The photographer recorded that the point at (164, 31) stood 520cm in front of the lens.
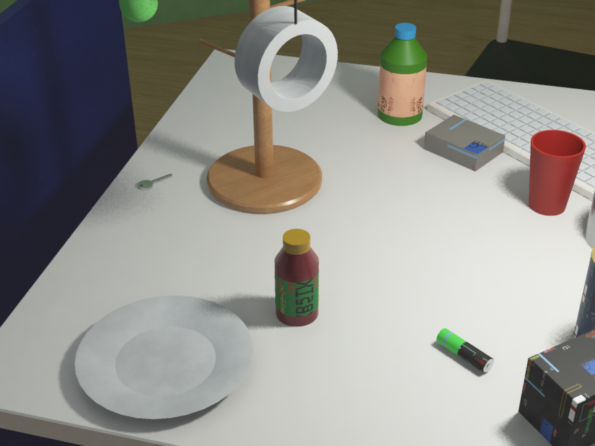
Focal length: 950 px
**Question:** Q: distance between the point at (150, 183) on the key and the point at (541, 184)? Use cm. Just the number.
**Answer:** 72.4

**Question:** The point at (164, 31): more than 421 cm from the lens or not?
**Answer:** Yes

